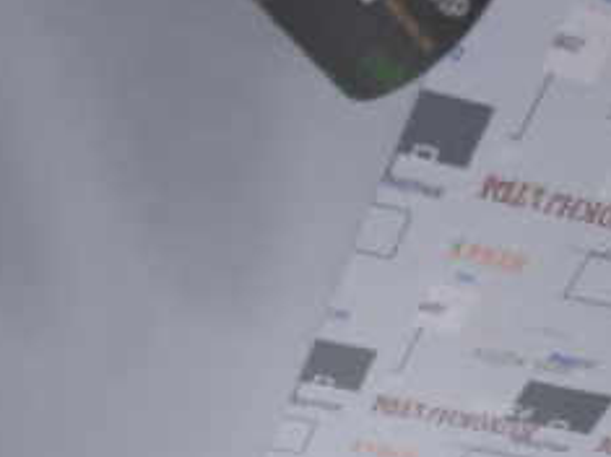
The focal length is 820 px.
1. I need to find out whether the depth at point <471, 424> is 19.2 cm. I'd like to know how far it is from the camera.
Approx. 17.4 cm.
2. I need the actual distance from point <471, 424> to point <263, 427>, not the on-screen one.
Approx. 4.4 cm.
